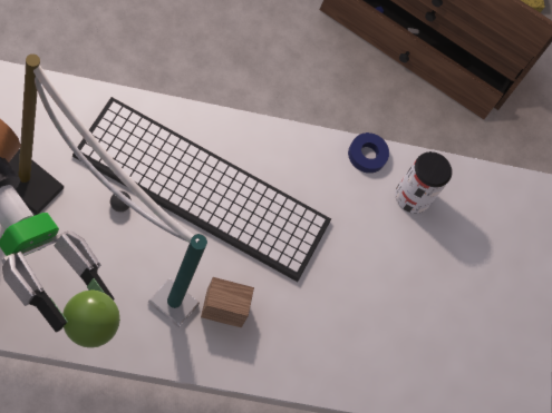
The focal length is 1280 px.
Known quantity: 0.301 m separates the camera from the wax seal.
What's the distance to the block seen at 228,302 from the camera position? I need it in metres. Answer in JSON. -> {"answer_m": 2.04}
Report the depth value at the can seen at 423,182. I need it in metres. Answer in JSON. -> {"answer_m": 2.14}
